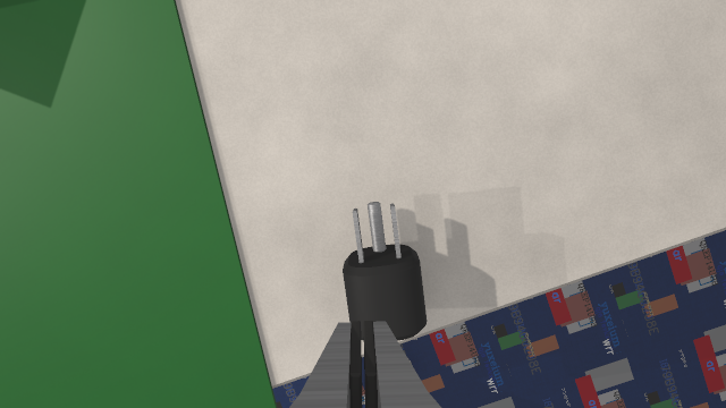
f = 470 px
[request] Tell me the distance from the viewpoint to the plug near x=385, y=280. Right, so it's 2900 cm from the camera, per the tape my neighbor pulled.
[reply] About 15 cm, going by the photo. Is 2900 cm a typo?
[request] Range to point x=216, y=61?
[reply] Around 17.4 cm.
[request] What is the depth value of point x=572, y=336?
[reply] Around 107.2 cm.
